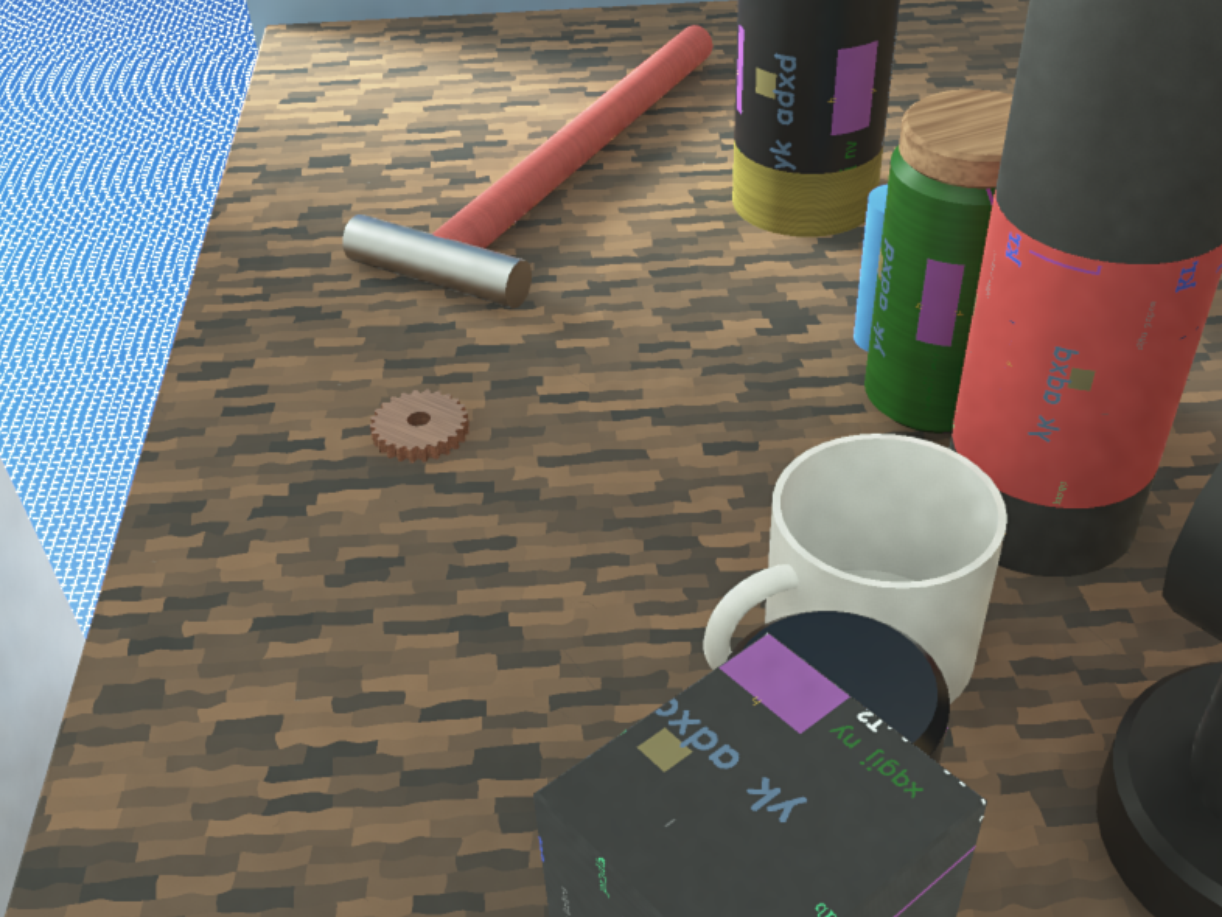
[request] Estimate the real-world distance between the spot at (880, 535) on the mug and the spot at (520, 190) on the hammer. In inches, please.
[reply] ~13.9 in.
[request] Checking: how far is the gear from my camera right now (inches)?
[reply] ~25.4 in.
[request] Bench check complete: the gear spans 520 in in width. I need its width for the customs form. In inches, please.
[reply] 520 in can't be right. It looks like about 1.8 in.
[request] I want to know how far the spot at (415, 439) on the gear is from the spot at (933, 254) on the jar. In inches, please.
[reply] ~10.1 in.
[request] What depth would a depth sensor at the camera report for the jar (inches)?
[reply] ~22.9 in.
